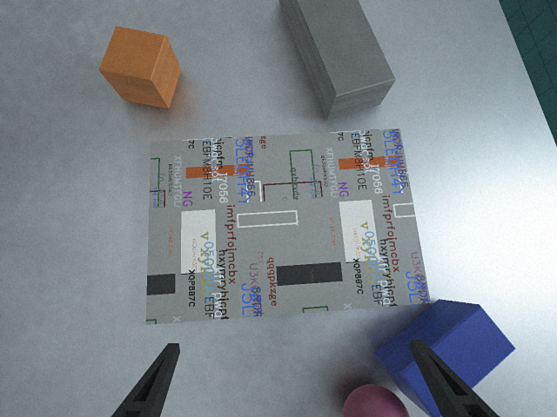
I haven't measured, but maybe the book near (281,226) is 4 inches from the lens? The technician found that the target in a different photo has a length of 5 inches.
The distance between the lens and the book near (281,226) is 9 inches.
